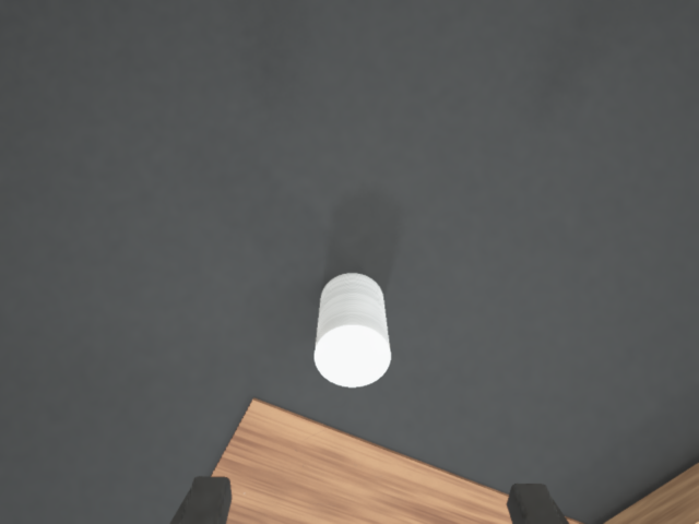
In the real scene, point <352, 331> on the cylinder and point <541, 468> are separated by 154 mm, point to point.
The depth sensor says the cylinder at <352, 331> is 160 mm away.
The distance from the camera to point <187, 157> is 173 mm.
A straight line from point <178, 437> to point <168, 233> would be 109 mm long.
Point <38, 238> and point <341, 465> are 172 mm apart.
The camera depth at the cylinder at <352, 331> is 160 mm.
